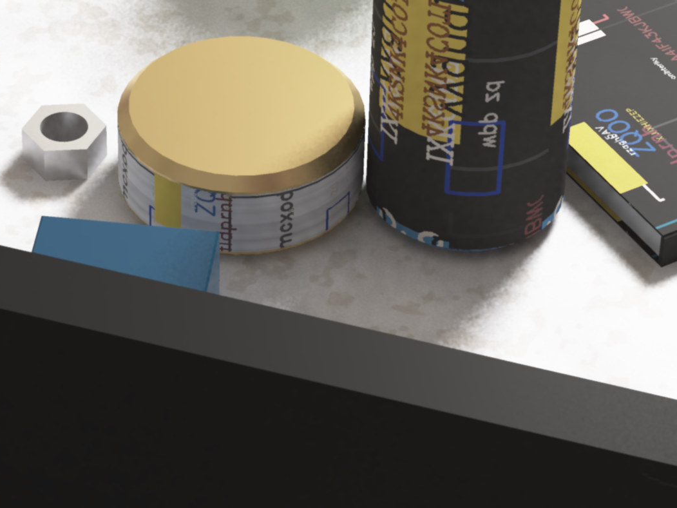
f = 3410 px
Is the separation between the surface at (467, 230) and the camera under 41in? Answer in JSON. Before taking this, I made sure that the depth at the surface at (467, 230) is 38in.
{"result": true}
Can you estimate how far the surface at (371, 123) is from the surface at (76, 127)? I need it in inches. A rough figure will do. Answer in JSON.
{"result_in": 4}
